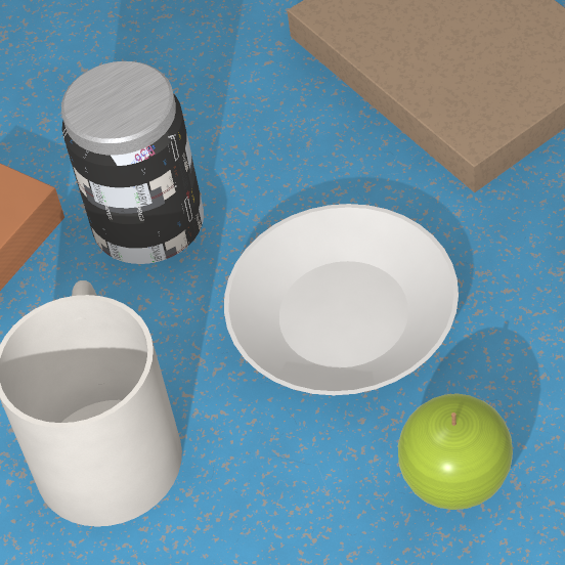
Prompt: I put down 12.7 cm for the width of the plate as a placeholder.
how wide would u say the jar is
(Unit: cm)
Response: 7.2

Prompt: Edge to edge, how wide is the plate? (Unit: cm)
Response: 14.8

